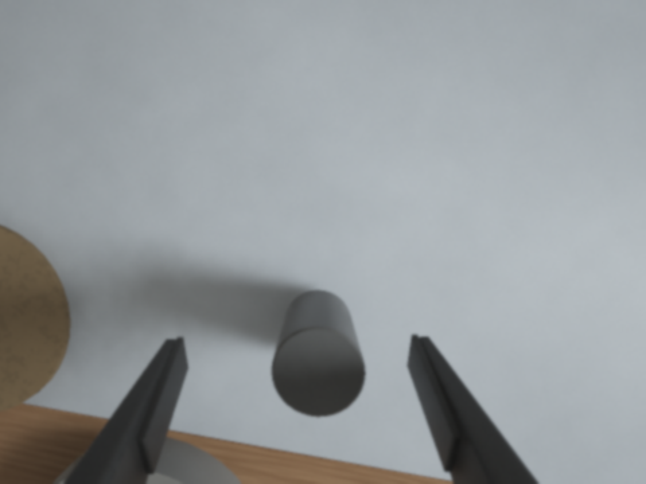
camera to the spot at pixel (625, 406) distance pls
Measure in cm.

Around 19 centimetres

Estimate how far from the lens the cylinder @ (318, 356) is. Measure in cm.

Around 12.9 centimetres

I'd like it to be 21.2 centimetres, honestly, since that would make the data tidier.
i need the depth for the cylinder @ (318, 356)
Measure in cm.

Around 12.9 centimetres

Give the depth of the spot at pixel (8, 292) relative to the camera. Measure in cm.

Around 17.6 centimetres

